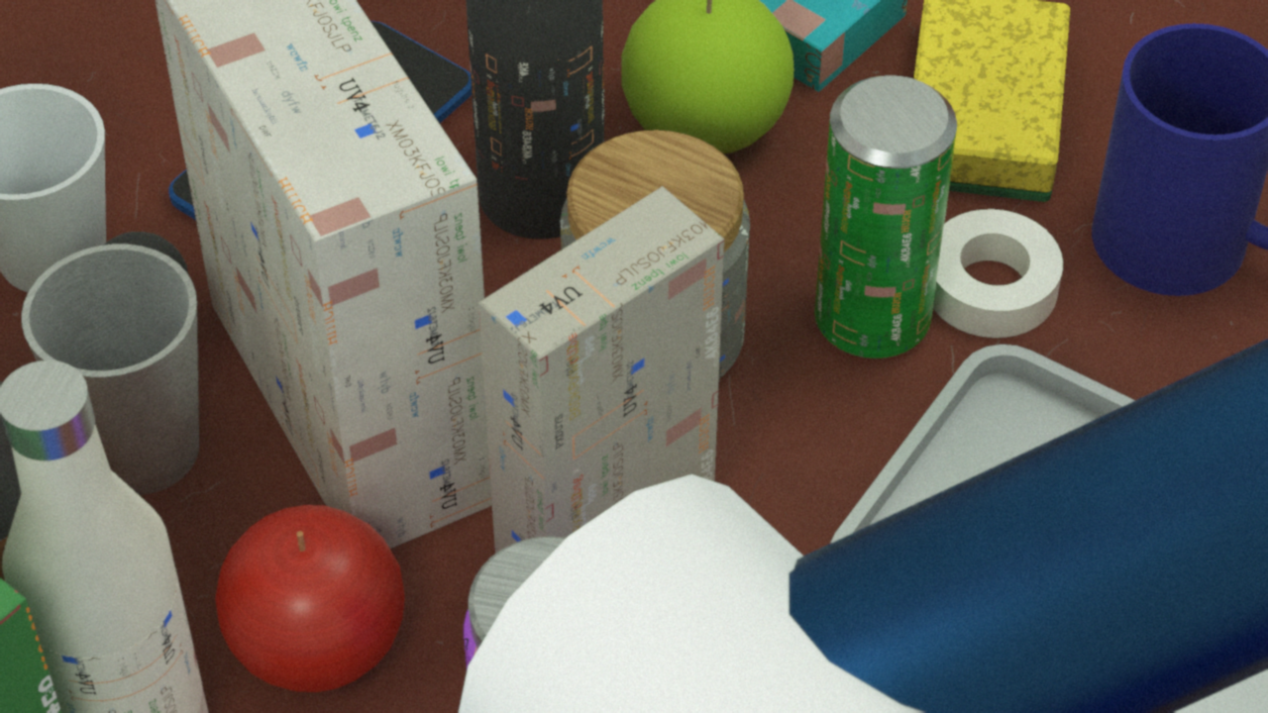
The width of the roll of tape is 2.2 inches.
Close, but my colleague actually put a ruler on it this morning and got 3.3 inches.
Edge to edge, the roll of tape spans 3.3 inches.
